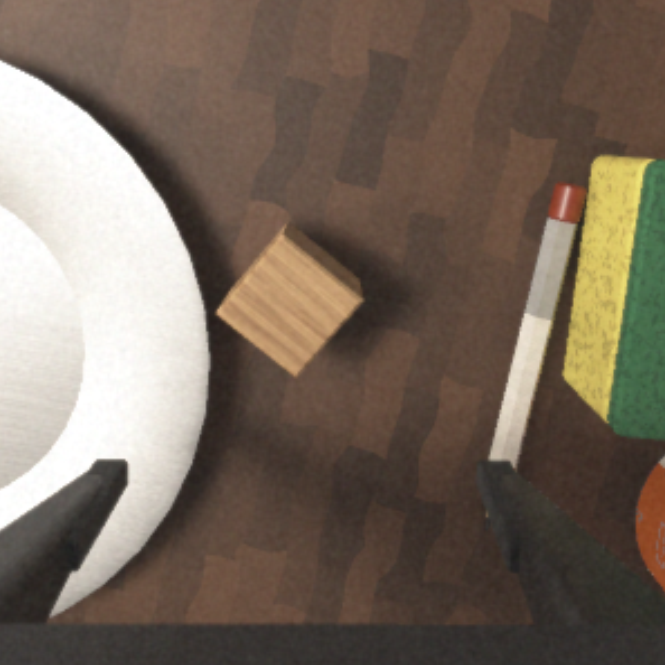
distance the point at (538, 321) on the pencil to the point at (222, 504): 119 millimeters
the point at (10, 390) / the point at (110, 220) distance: 67 millimeters
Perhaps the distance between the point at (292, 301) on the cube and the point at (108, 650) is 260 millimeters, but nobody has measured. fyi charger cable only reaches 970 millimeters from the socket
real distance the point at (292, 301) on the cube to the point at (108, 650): 110 millimeters
